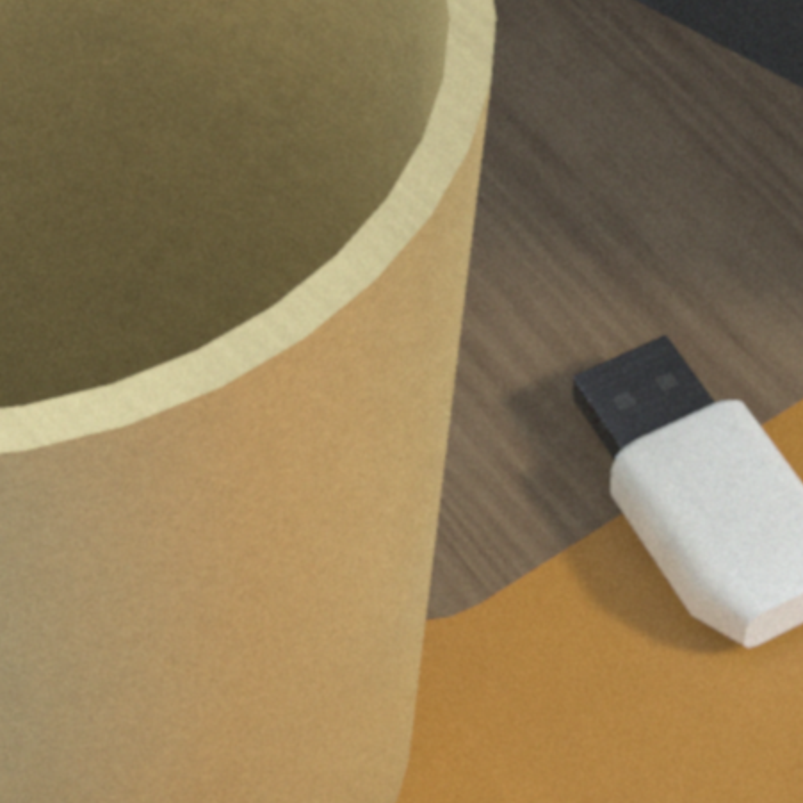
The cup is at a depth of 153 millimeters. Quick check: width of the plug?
approximately 13 millimeters

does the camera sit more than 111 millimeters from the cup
yes

